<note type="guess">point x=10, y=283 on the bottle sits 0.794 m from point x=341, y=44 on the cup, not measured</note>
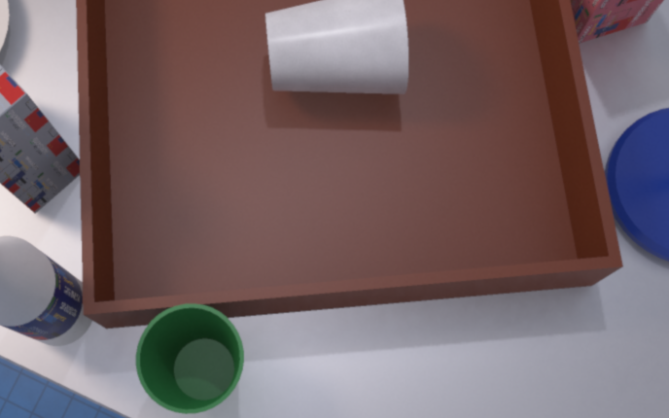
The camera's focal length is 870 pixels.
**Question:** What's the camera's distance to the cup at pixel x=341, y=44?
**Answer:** Roughly 0.693 m from the viewpoint.

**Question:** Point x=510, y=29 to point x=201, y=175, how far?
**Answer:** Close to 0.302 m.

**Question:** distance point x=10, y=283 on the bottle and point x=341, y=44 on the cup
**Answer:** About 0.315 m.

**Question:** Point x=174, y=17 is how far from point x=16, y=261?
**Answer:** I get 0.319 m.

